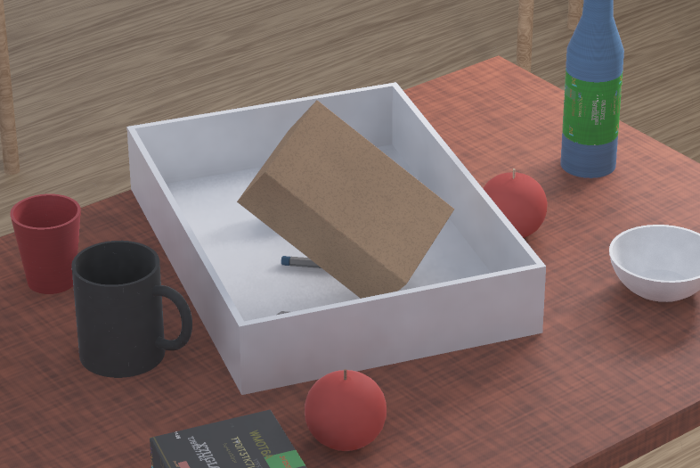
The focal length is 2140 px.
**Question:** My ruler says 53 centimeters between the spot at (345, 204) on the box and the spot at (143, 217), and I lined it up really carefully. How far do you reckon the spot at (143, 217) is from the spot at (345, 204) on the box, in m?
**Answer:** It comes to 0.53 meters.

